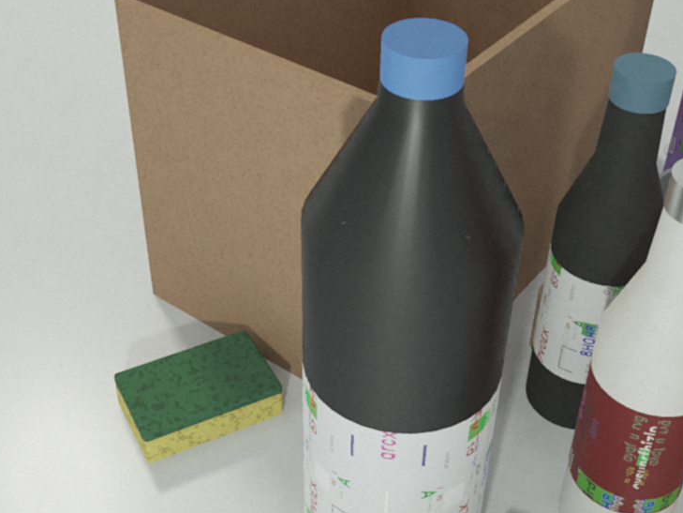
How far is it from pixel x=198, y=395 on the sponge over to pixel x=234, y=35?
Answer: Close to 23.1 centimetres.
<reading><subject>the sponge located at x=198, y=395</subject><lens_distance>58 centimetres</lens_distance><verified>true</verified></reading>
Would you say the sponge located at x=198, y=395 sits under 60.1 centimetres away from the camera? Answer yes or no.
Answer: Yes
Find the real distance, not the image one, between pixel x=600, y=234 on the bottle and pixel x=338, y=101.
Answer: I get 14.4 centimetres.
